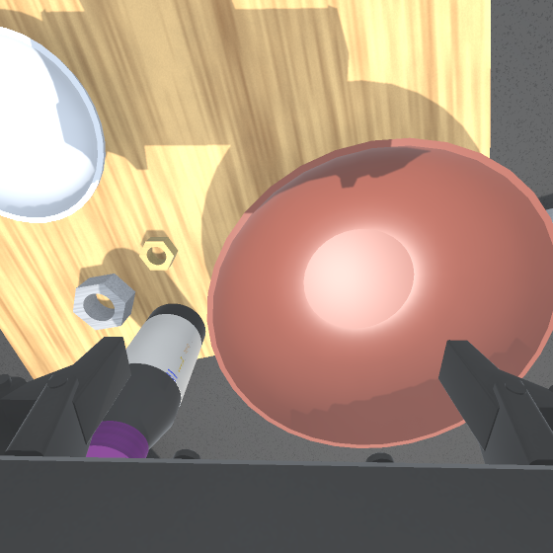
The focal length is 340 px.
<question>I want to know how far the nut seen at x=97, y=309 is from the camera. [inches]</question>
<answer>That's 9.3 inches.</answer>
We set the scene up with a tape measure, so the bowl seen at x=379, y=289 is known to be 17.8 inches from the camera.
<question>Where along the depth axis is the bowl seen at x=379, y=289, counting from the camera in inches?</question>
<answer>17.8 inches from the camera.</answer>
